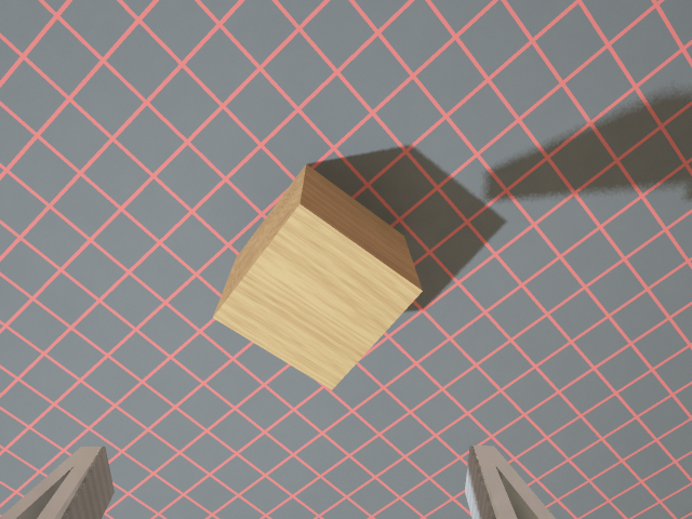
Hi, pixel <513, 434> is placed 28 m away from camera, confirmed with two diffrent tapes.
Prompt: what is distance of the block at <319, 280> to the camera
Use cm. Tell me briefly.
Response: Around 18.7 centimetres.

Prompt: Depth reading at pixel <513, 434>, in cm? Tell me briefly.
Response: It looks closer to 28.3 centimetres, so I'd double-check that 28 m.

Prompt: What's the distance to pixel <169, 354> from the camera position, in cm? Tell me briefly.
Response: About 25.8 centimetres.

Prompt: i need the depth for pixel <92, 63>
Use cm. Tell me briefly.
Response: Its depth is about 20.5 centimetres.

